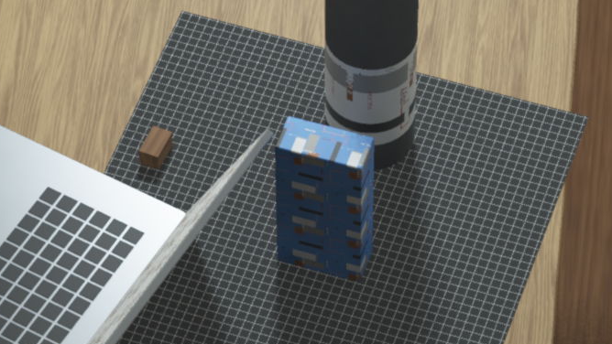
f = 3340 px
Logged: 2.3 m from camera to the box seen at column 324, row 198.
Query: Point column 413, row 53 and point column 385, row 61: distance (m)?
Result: 0.03 m
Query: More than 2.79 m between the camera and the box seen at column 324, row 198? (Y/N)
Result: N
